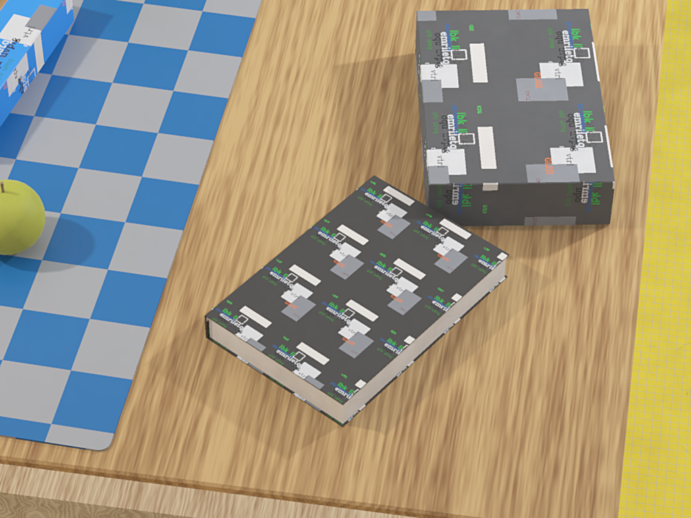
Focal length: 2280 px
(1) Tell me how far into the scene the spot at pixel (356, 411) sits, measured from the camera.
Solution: About 1.7 meters.
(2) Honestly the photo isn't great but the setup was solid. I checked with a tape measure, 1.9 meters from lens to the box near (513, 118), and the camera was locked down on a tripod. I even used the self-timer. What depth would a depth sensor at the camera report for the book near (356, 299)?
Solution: About 1.79 meters.
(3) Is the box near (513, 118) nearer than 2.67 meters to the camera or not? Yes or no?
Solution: Yes.
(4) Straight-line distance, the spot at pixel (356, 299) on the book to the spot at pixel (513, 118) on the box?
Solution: About 0.23 meters.
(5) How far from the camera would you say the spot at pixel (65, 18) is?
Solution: About 2.04 meters.
